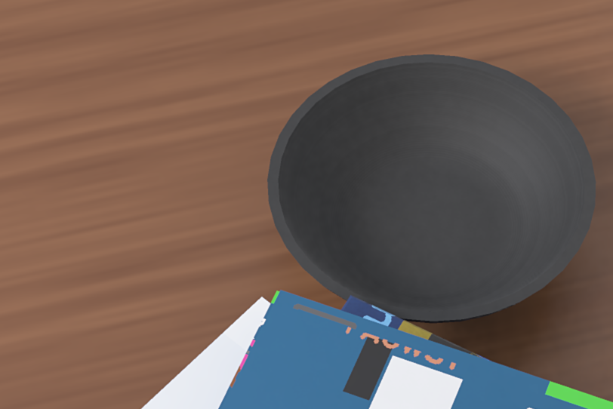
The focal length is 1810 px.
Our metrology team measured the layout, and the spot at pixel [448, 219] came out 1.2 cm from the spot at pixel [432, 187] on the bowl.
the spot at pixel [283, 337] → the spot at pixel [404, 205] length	9.9 cm
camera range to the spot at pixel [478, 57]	54.9 cm
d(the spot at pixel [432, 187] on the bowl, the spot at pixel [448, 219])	1.2 cm
